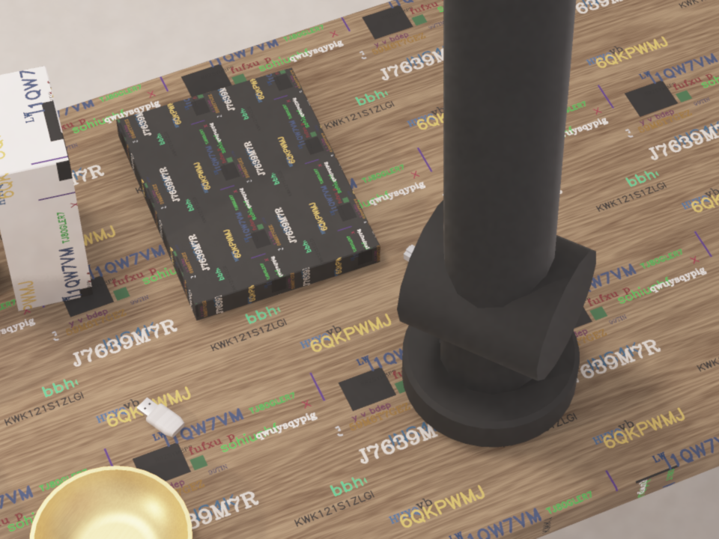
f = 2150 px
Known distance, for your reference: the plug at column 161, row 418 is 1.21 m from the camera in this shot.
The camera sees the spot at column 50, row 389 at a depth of 1.23 m.
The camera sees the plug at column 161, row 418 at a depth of 1.21 m.
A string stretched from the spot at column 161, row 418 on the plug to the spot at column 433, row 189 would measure 0.23 m.
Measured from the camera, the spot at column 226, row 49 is 2.09 m away.
